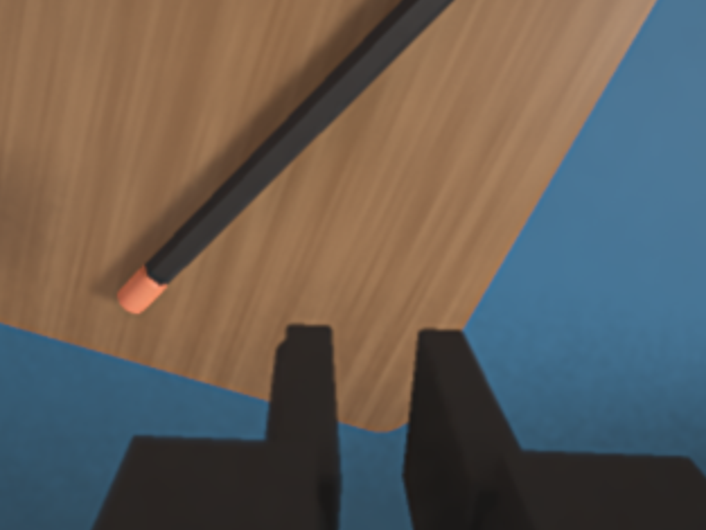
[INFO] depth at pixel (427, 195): 5.3 inches
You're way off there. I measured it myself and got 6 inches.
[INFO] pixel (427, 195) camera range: 6 inches
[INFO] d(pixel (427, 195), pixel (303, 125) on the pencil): 1.7 inches
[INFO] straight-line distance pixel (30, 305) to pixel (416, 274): 4.7 inches
